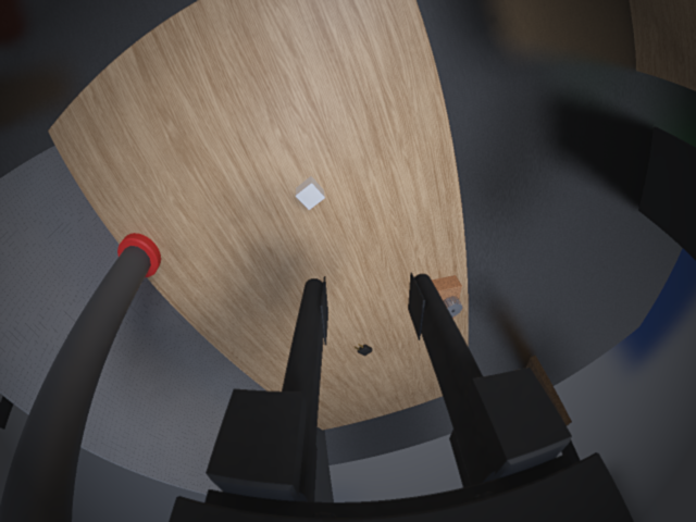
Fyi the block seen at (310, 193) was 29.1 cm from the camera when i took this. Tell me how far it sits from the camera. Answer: 29.1 cm
